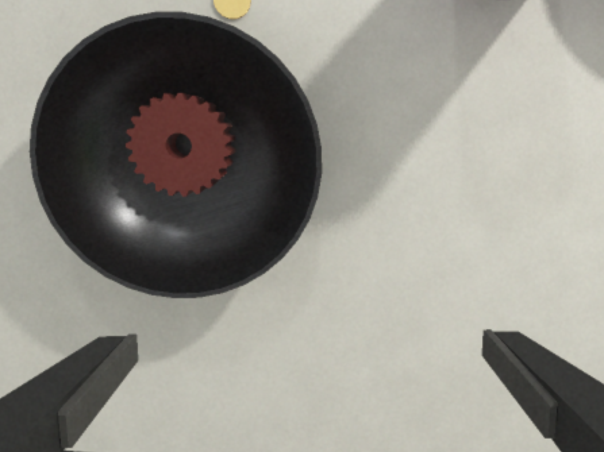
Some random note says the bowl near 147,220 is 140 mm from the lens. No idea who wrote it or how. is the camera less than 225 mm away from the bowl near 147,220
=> Nope.
